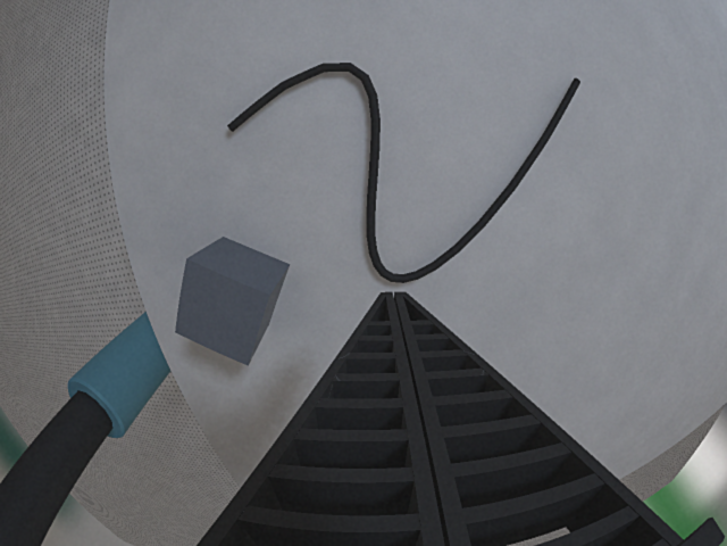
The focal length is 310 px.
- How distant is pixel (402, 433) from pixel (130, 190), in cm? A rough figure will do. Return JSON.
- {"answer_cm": 23}
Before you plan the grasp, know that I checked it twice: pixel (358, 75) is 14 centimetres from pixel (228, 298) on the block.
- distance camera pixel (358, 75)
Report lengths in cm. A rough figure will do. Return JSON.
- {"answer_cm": 15}
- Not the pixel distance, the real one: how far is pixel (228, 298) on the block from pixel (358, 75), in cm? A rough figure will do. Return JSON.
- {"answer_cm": 14}
